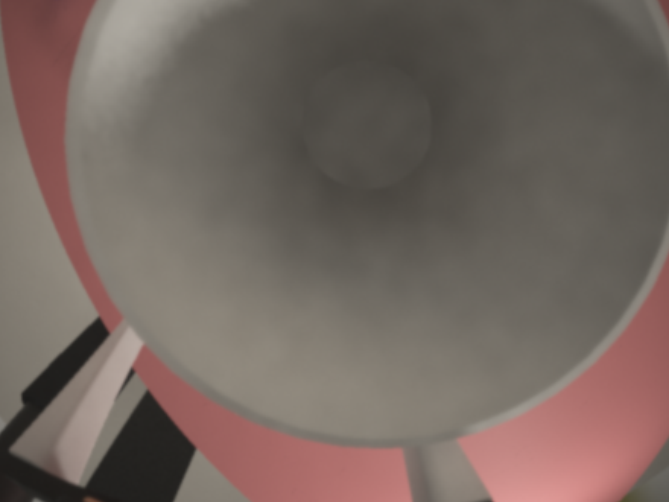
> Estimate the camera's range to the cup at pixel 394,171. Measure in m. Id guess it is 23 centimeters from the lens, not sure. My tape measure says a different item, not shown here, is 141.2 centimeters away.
0.132 m.
